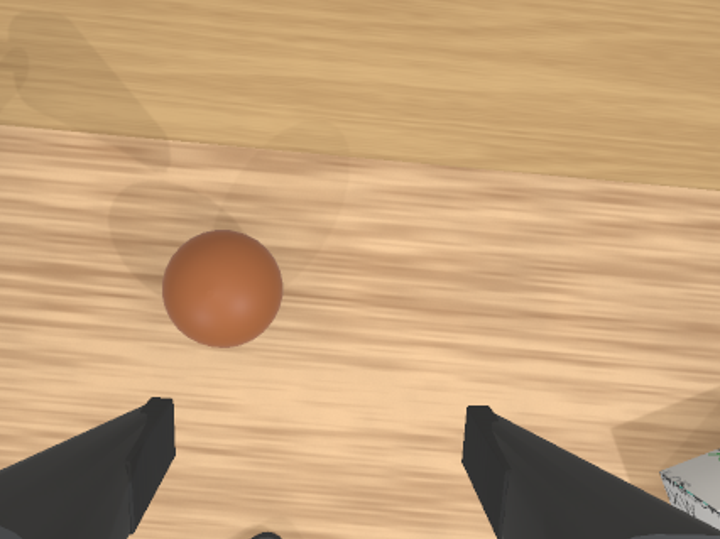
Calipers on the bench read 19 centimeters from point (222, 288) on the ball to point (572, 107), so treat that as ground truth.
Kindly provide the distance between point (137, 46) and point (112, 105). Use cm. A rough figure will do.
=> 3
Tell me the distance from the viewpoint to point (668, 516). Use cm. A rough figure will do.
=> 7
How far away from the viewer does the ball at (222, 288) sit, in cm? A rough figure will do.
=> 20
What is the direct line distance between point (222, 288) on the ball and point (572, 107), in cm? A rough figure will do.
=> 19
